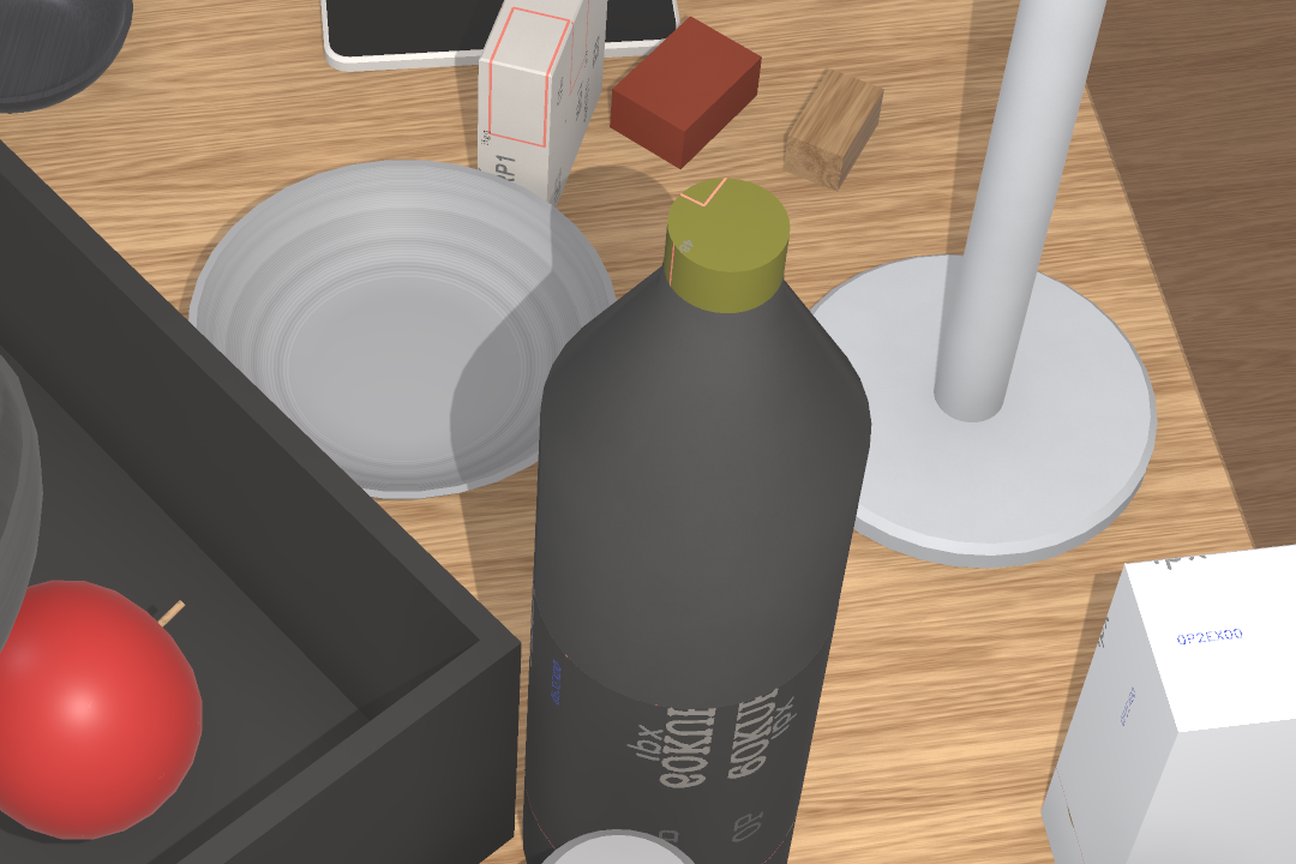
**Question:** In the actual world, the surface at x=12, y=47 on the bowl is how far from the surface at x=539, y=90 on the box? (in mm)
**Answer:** 239 mm

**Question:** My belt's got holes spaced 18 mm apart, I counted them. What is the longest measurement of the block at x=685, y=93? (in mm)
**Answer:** 56 mm

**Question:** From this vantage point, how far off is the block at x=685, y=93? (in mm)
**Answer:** 1134 mm

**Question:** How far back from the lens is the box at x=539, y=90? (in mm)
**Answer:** 1055 mm

